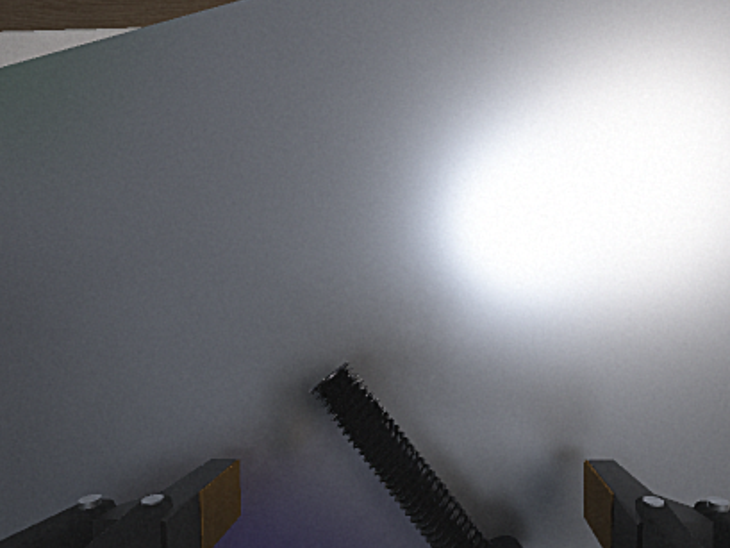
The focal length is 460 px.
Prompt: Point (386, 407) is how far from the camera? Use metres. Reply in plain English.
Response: Its depth is about 0.163 m.

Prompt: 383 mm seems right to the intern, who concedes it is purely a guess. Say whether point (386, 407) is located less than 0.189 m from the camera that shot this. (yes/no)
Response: Yes

